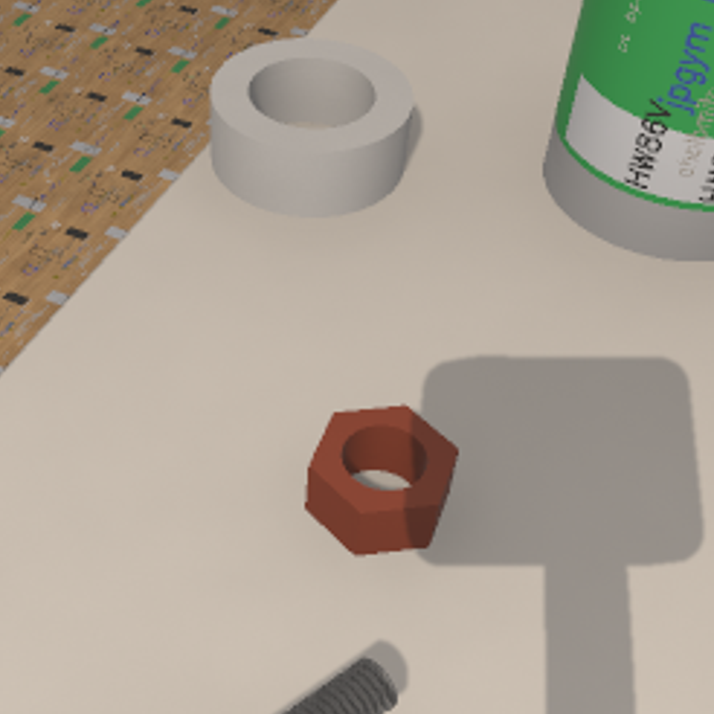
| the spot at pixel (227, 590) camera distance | 0.216 m. |
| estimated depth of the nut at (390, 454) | 0.237 m. |
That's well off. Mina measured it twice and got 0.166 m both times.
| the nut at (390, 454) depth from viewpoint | 0.166 m. |
